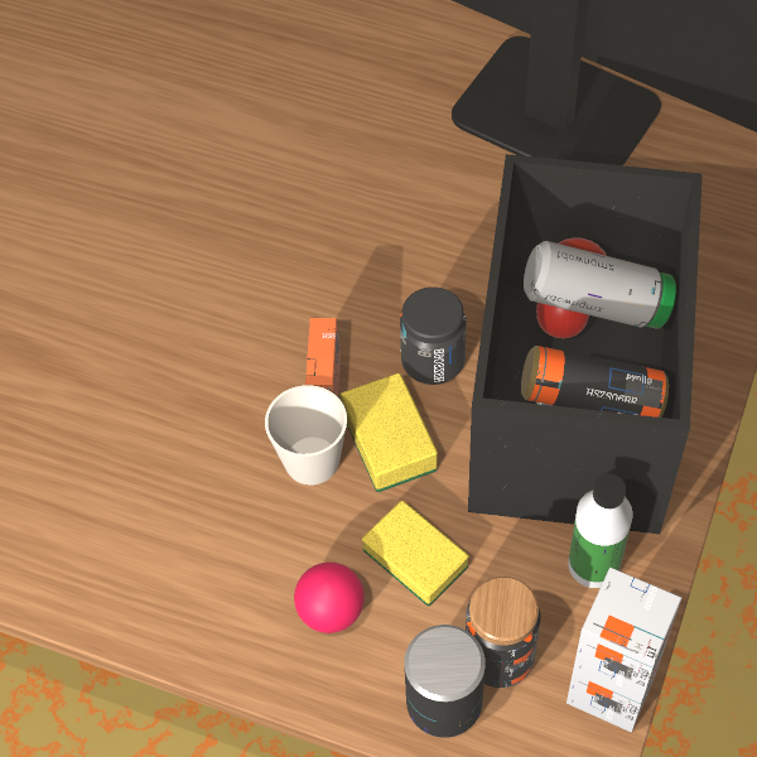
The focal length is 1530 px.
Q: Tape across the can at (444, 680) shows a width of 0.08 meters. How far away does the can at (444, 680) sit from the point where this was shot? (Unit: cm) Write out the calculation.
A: True size ≈ 8.0 cm (given)
Edges: (405, 681), (483, 681)
Size in pixels = 483 - 405 = 78 px
Distance = focal length · true size / size in pixels = 1530 · 8.0 / 78 = 156.9 cm
